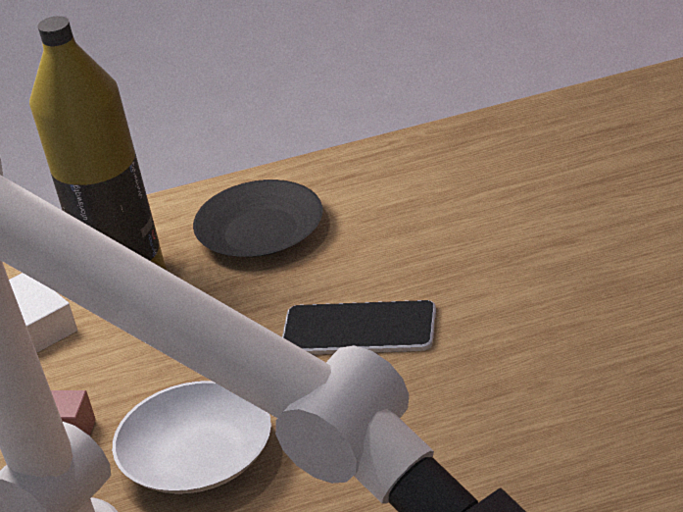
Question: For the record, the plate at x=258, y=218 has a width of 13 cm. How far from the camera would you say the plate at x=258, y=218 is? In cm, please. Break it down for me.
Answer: Actual size = 13.0 cm (as stated)
Opposite edges: (194, 220), (321, 215)
Size in the image = sqrt((321 - 194)^2 + (220 - 215)^2) = 127 px
Focal length ≈ 1620 px
Depth = focal length * actual size / size in the image = 1620 * 13.0 / 127 = 165.8 cm
